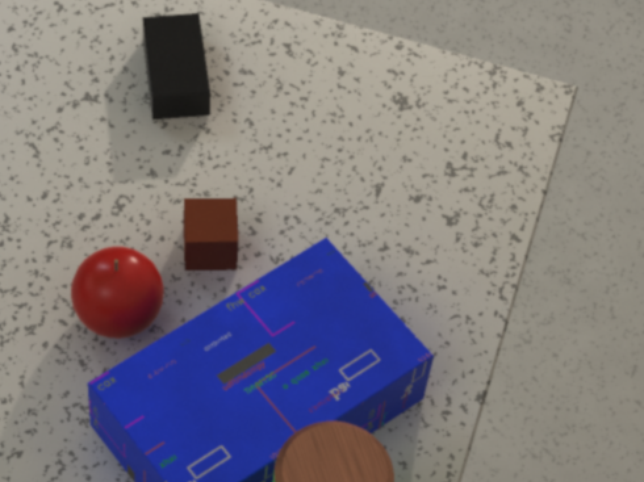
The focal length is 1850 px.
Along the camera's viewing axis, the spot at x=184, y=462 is 108.9 cm out.
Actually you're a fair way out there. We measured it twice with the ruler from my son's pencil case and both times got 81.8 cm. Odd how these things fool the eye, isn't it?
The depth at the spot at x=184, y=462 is 81.8 cm.
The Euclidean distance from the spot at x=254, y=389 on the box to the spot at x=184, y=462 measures 4.9 cm.
